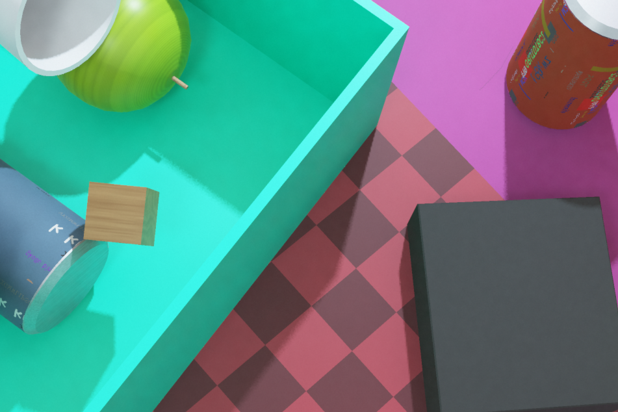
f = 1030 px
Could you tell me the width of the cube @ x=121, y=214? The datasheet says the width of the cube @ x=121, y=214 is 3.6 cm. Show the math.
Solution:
Physical span ≈ 3.6 cm, as given
There's nothing to calculate: the width is 3.6 cm.
